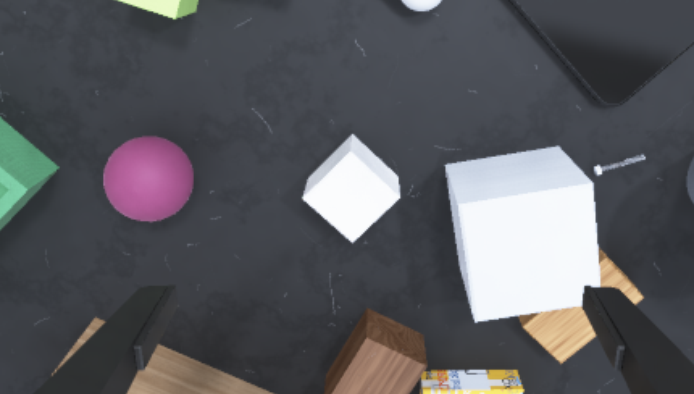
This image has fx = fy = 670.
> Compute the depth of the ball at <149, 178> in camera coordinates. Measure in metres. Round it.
0.32 m.
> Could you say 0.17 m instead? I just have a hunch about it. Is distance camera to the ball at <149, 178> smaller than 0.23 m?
No.
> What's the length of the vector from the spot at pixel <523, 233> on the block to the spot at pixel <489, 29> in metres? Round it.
0.11 m.
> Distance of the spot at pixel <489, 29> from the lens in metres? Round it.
0.33 m.
